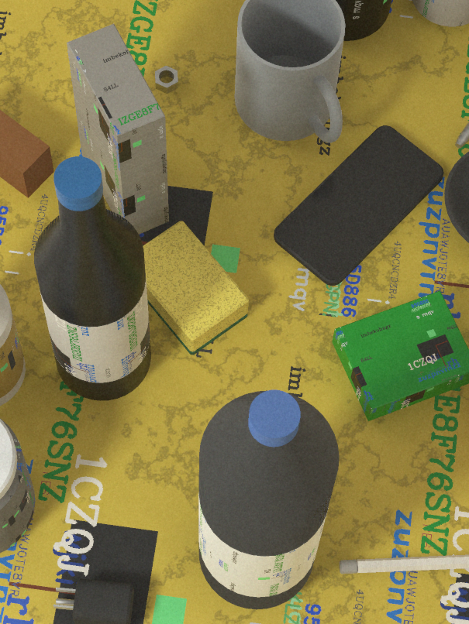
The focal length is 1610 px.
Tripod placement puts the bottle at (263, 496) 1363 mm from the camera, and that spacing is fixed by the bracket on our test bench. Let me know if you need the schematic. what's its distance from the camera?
1363 mm.

